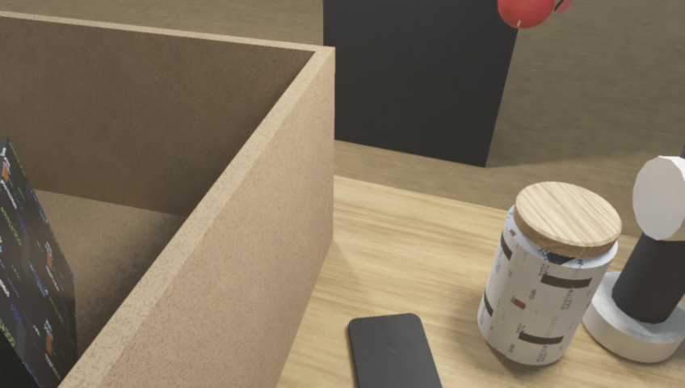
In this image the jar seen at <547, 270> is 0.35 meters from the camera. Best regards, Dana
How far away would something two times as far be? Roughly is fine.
0.7 meters
